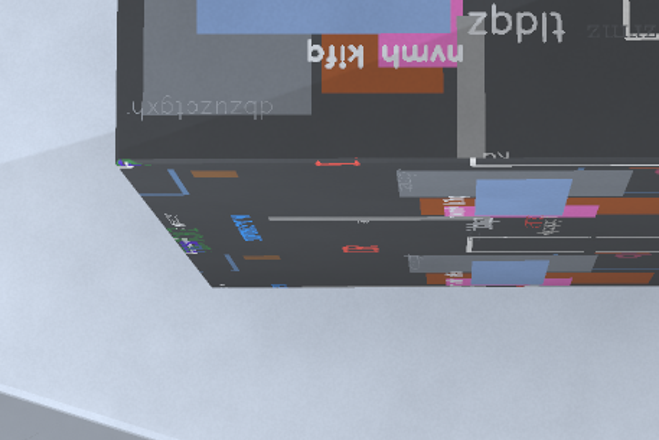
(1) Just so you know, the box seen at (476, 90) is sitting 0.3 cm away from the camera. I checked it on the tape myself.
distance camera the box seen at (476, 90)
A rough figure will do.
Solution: Roughly 52 cm. The 0.3 cm figure must have the wrong number or unit.
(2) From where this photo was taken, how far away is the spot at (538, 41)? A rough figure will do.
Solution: 53 cm
